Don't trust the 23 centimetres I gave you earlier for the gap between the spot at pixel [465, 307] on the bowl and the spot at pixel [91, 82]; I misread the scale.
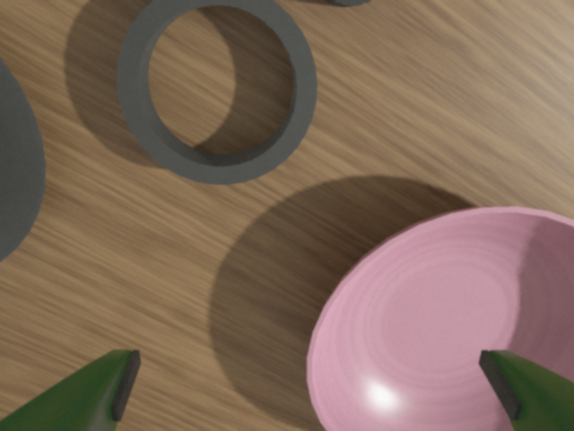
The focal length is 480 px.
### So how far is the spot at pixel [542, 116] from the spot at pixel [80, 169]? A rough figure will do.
26 centimetres

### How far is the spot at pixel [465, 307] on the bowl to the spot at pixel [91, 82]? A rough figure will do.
26 centimetres

